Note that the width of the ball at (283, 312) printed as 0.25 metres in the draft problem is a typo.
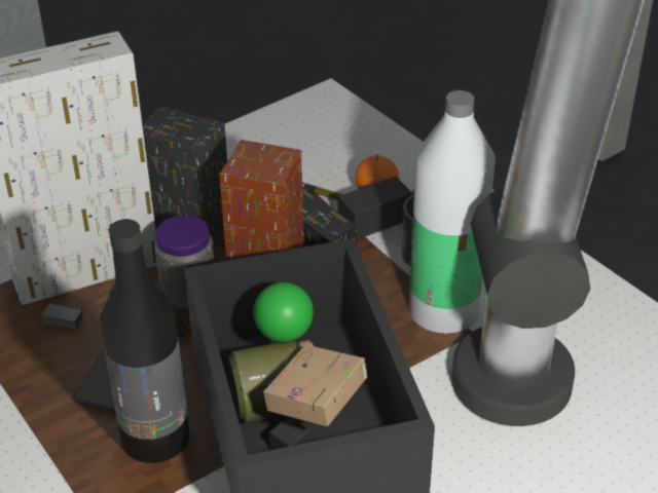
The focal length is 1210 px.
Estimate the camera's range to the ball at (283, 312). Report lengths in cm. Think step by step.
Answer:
Real size ≈ 6.4 cm
Edge pixels: (262, 333), (303, 291)
Size in pixels = sqrt((303 - 262)^2 + (333 - 291)^2) = 59 px
Distance = focal length * real size / size in pixels = 1210 * 6.4 / 59 = 131.3 cm
